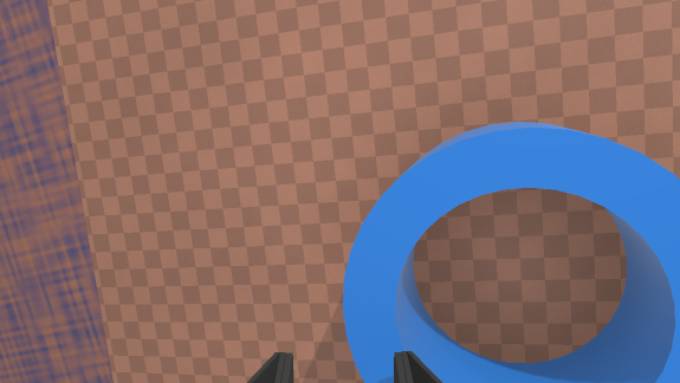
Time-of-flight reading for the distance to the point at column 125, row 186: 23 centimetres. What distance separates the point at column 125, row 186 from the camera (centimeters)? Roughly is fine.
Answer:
23 centimetres.
